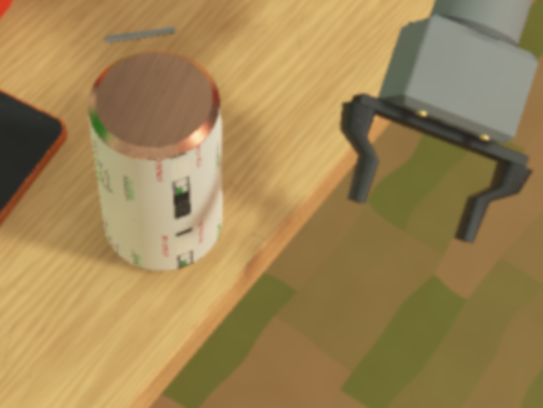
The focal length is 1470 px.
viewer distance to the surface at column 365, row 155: 709 millimetres.
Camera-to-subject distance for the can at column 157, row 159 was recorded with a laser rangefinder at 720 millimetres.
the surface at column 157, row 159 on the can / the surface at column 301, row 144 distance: 166 millimetres.
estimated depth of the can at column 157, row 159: 720 millimetres.
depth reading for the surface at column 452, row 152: 1766 millimetres.
